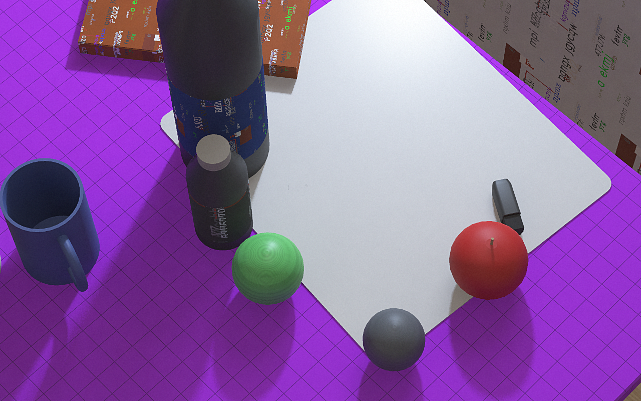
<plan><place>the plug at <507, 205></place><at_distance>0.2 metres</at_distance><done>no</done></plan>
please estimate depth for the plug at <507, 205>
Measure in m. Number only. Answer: 1.53
